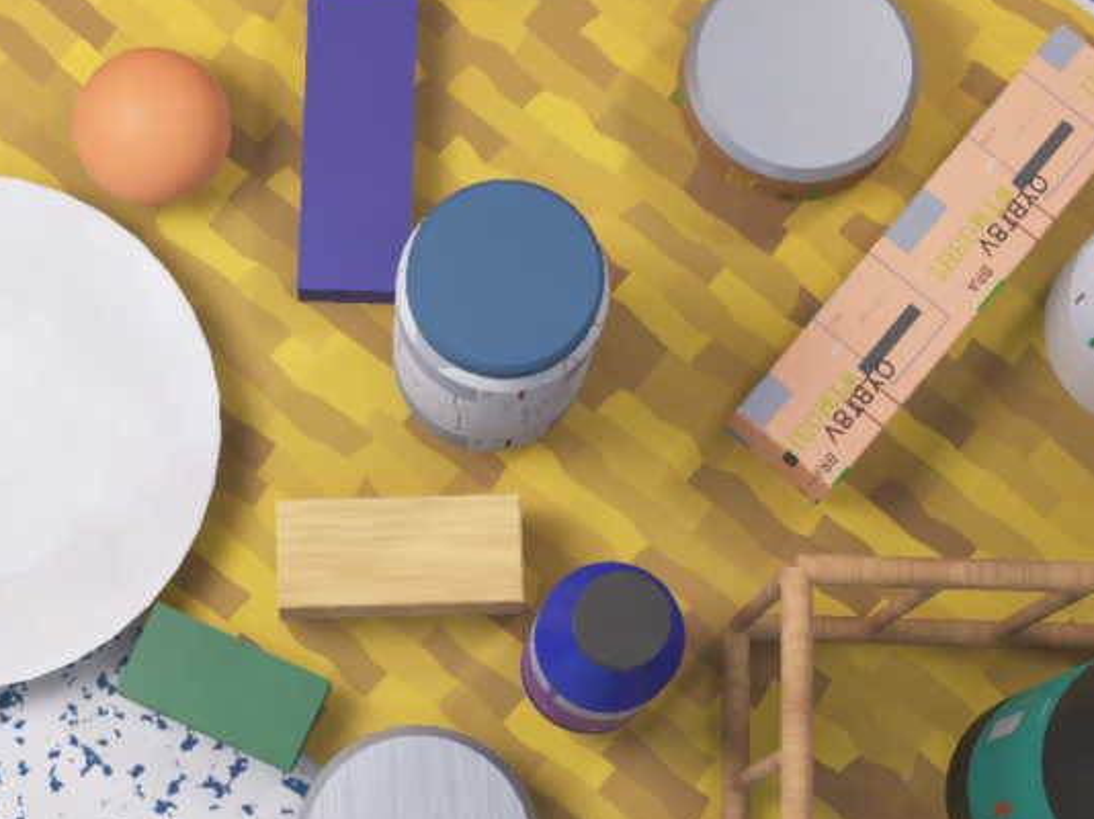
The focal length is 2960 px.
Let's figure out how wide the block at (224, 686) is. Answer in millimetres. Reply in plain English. I'd put it at 35 millimetres.
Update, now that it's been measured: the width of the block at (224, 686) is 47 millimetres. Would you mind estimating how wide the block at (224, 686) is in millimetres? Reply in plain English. The stated value is 47 millimetres.
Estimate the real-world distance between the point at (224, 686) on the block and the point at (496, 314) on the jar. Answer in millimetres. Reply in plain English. I get 245 millimetres.
